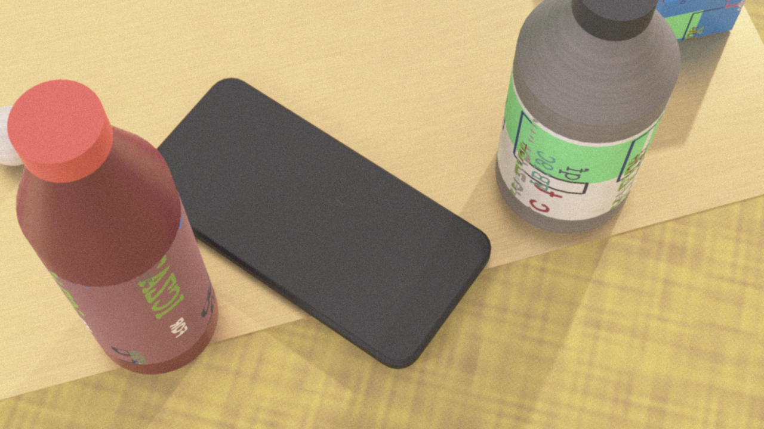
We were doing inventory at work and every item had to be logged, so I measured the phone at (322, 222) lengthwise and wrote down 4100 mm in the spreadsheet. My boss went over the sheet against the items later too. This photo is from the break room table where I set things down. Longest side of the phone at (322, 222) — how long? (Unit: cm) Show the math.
4100 mm can't be right, so I'll go by the picture.
Depth ≈ 53.8 cm
Edges: (177, 124), (452, 311)
Span in pixels = sqrt((452 - 177)^2 + (311 - 124)^2) = 333 px
Focal length ≈ 1180 px
Physical span = depth * span in pixels / focal length = 53.8 * 333 / 1180 = 15.2 cm
